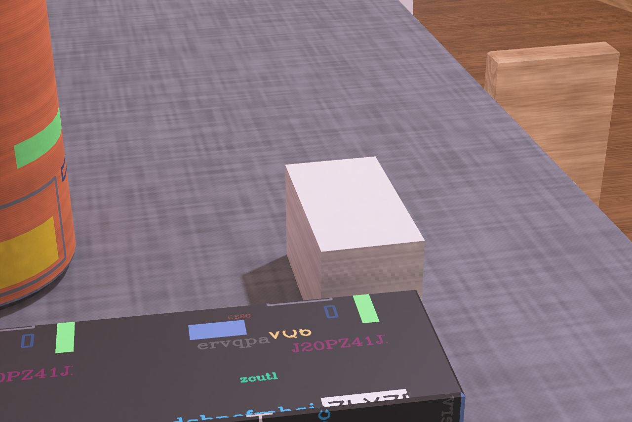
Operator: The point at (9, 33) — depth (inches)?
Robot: Somewhere near 12.7 inches.
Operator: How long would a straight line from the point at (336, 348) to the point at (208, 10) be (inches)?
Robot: They're about 15.6 inches apart.
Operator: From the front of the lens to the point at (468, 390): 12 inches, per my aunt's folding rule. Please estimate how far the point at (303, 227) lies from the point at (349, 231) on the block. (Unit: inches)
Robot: Straight line: 0.8 inches.
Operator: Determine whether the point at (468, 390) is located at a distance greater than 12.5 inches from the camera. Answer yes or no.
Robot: No.
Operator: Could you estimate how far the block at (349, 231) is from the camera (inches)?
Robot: 12.4 inches.
